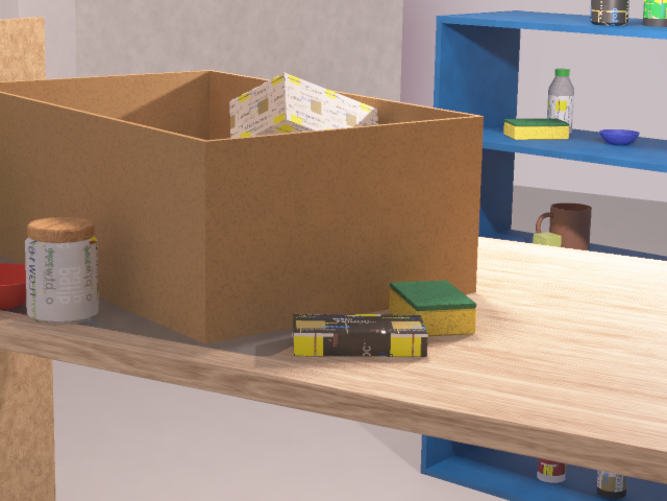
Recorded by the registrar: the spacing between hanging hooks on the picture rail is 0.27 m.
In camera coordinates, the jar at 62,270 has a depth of 1.62 m.
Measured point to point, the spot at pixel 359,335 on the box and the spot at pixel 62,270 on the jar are 0.34 m apart.
